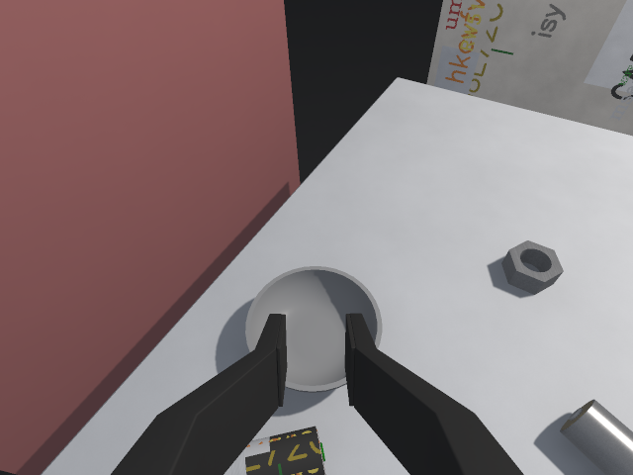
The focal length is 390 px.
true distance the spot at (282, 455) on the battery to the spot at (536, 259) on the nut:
22 cm
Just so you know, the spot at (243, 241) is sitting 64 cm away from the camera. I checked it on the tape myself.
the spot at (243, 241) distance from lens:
64 cm
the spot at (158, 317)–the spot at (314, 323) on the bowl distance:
34 cm
